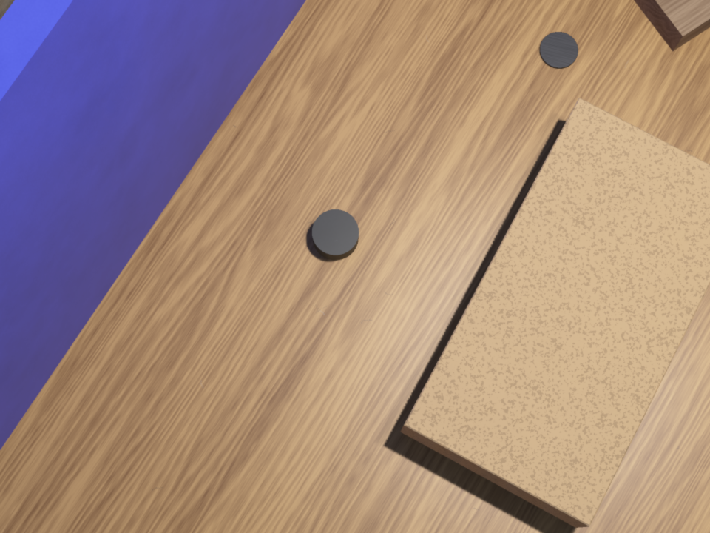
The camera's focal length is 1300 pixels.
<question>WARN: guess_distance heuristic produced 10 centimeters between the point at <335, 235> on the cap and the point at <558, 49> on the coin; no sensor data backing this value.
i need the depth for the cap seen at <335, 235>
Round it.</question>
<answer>Roughly 82 centimeters</answer>
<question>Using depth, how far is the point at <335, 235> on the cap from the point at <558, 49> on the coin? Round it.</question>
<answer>Roughly 20 centimeters</answer>
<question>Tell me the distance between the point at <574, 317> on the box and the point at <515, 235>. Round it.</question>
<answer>Roughly 6 centimeters</answer>
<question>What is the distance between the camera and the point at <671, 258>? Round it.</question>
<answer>Roughly 79 centimeters</answer>
